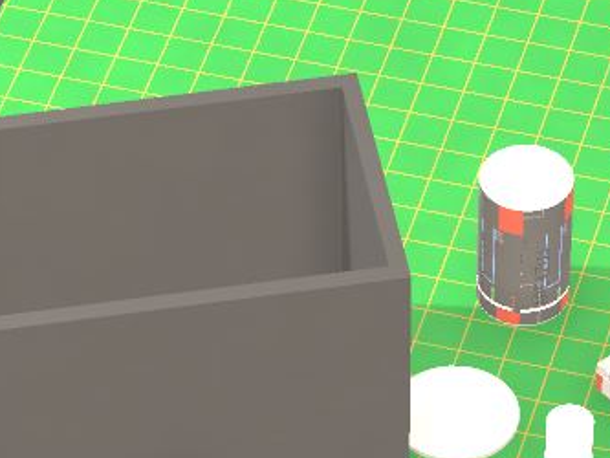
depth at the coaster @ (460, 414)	3.32 m.
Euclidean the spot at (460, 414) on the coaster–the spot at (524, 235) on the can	0.13 m.
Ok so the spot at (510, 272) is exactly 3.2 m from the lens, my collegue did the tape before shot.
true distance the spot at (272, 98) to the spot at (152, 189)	0.11 m.
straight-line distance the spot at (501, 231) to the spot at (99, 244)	0.27 m.
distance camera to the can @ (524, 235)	3.17 m.
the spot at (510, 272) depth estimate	3.2 m.
